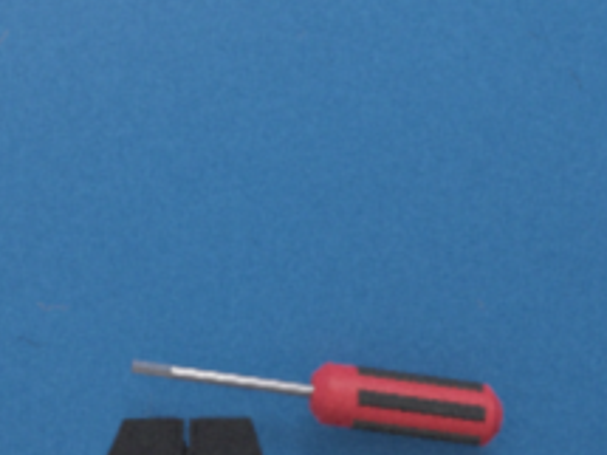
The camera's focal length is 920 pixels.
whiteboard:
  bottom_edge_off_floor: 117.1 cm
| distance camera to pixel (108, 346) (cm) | 23.4 |
